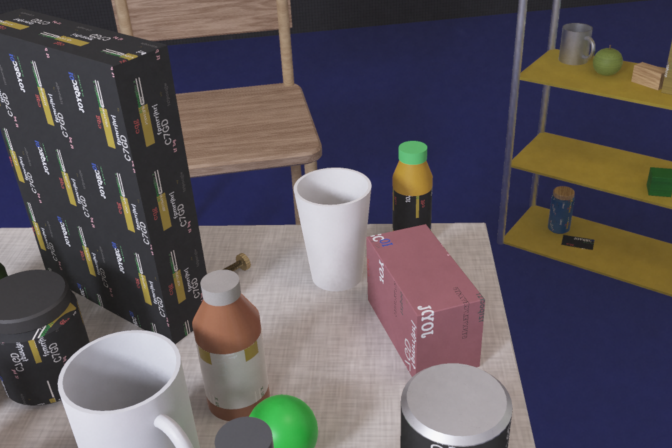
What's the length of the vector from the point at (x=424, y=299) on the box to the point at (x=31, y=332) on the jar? Approximately 326 mm
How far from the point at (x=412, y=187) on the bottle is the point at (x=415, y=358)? Approximately 214 mm
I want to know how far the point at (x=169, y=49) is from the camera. Approximately 3597 mm
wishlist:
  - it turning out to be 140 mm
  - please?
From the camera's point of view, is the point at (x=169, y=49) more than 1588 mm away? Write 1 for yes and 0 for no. 1
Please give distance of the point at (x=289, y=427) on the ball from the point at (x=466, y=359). Approximately 186 mm
